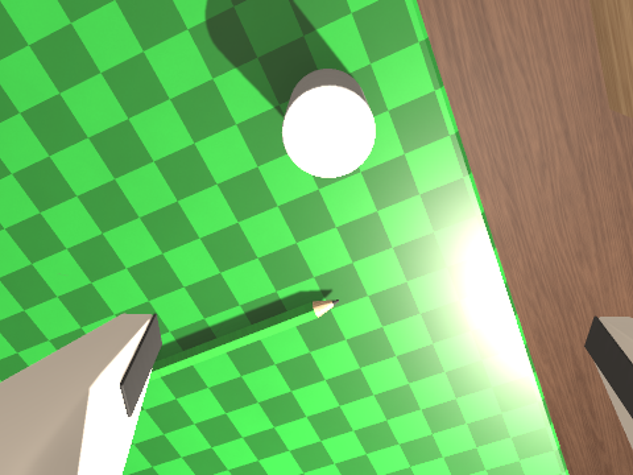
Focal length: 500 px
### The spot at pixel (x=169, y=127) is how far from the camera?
It's roughly 22.9 cm from the lens.

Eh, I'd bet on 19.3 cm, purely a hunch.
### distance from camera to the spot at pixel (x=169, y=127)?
About 22.9 cm.

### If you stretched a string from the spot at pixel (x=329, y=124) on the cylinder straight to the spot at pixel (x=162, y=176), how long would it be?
It's about 9.6 cm.

